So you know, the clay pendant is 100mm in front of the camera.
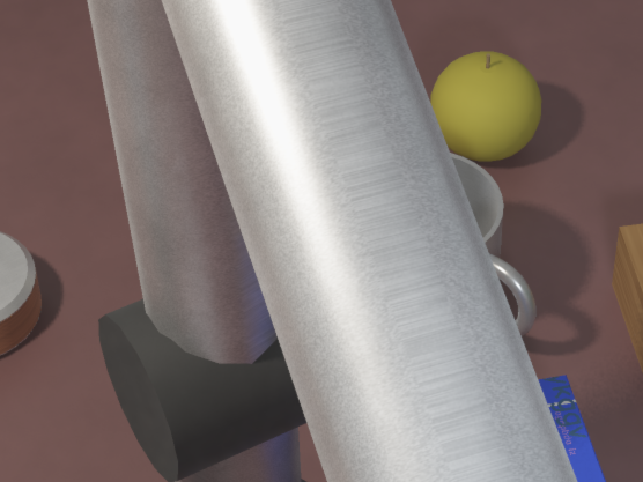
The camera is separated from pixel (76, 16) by 1344mm.
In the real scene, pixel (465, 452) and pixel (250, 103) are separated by 116mm, point to point.
